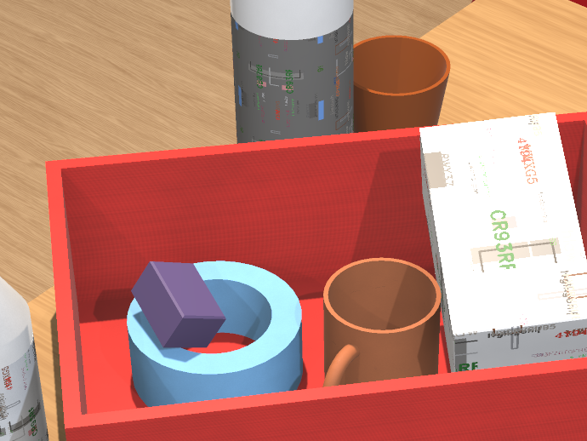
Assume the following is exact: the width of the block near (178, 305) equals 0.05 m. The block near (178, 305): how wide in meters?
0.05

